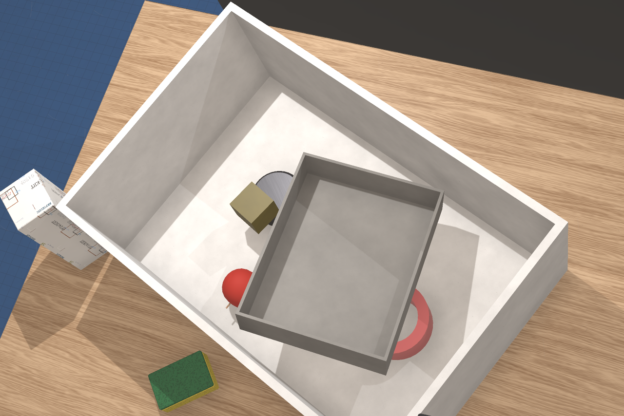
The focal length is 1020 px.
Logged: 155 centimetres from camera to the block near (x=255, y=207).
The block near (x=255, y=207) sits 155 centimetres from the camera.
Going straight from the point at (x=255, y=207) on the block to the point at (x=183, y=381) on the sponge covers 28 centimetres.
